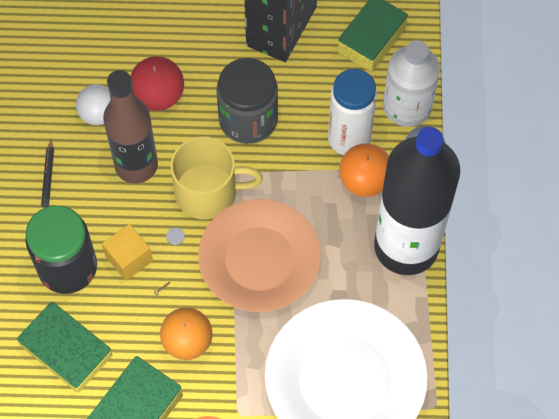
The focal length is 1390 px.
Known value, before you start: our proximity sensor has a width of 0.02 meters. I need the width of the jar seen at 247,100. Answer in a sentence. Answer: My estimate is 0.08 meters.
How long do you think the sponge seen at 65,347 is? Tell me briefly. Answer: Probably 0.11 meters.
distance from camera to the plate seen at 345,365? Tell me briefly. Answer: About 1.8 meters.
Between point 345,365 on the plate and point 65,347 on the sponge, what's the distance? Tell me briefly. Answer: Around 0.36 meters.
